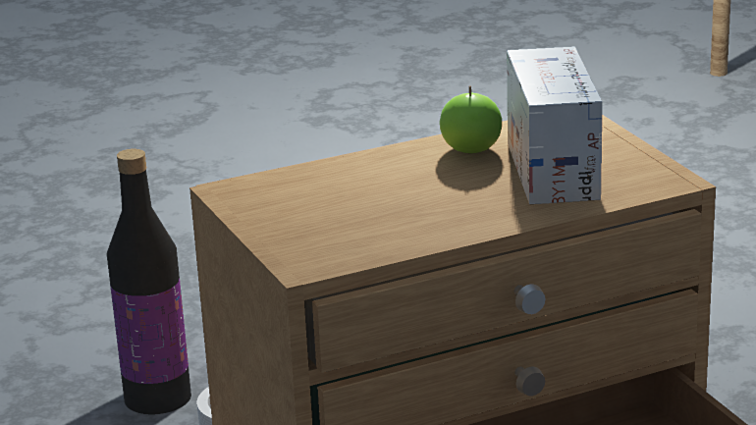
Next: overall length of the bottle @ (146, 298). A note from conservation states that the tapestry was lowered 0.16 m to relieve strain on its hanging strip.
around 0.31 m

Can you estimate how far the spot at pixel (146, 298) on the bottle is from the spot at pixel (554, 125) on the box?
around 0.57 m

